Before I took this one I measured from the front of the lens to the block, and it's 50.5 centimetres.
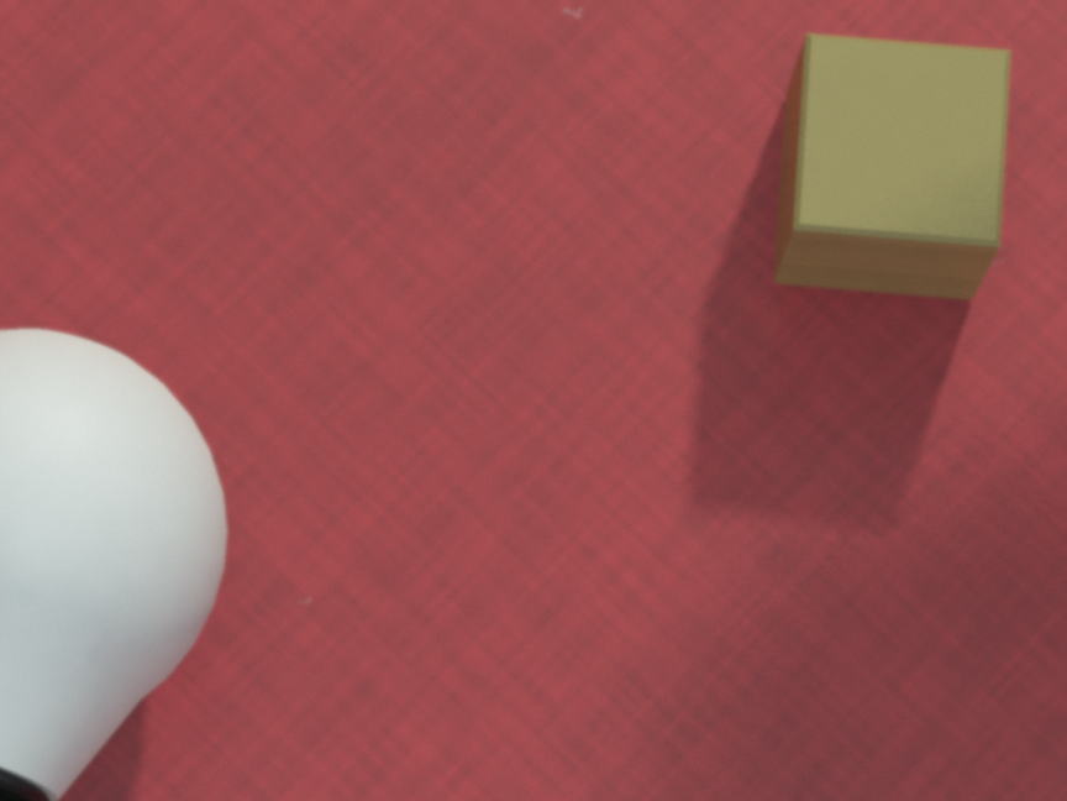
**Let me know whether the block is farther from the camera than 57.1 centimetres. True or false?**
false

